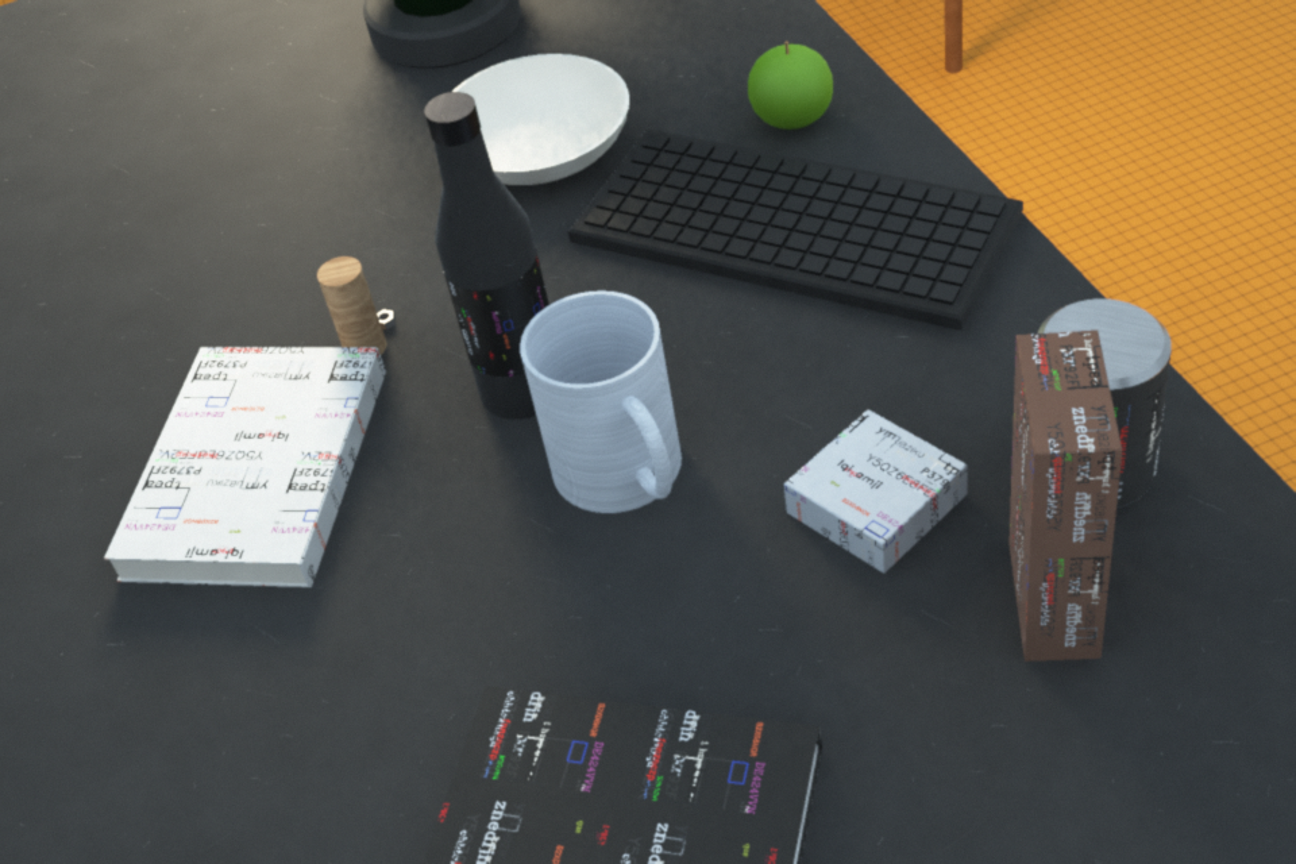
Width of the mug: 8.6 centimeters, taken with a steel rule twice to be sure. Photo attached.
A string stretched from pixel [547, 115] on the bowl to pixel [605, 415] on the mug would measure 47.2 centimeters.
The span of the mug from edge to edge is 8.6 centimeters.
